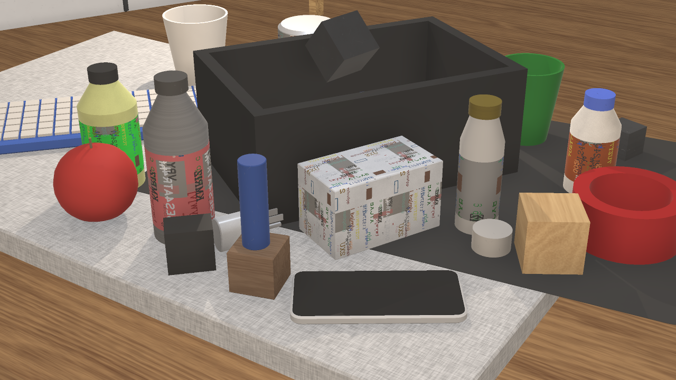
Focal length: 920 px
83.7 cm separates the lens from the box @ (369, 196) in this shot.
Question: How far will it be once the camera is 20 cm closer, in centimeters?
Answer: 63.7

